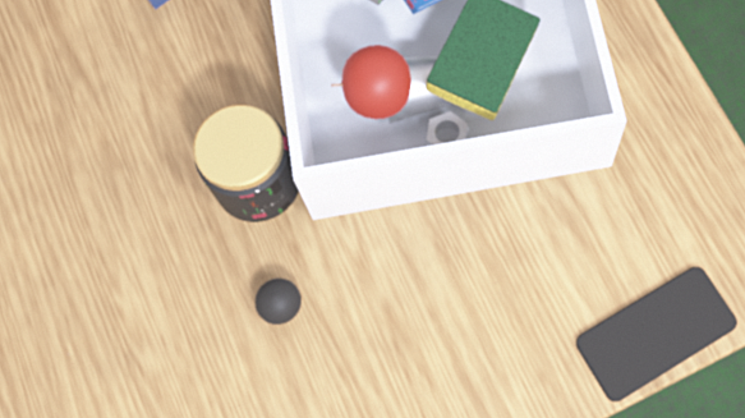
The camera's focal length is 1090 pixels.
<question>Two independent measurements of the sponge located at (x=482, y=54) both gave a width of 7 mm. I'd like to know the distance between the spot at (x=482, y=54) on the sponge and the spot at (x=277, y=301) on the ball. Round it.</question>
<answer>I get 30 centimeters.</answer>
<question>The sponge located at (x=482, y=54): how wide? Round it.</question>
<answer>It looks closer to 7 centimeters, so I'd double-check that 7 mm.</answer>
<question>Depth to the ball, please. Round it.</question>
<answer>The depth is 99 centimeters.</answer>
